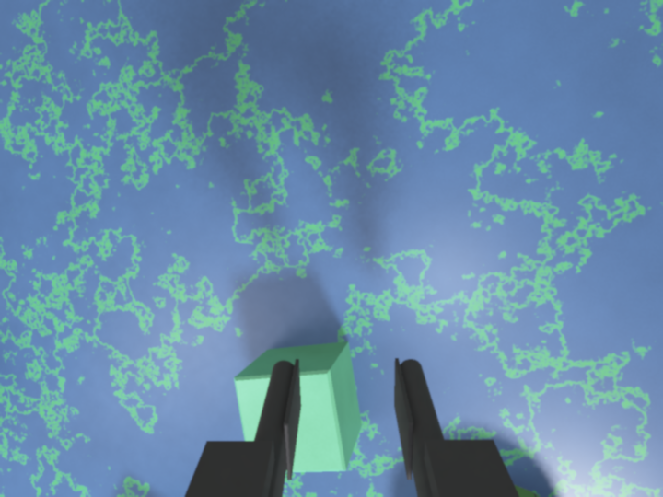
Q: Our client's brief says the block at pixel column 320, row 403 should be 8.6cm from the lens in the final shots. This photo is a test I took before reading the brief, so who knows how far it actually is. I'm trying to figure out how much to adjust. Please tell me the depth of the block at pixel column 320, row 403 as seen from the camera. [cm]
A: 20.5cm
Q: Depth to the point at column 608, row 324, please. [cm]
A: 21.9cm
